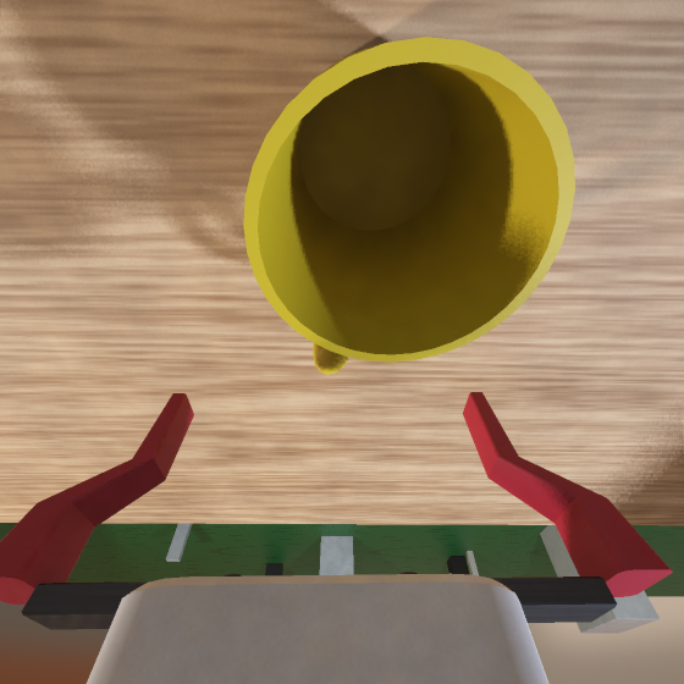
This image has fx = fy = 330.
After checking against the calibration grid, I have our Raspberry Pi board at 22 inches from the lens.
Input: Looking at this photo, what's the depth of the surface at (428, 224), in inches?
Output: about 5.7 inches
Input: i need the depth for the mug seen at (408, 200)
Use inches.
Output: about 6.2 inches
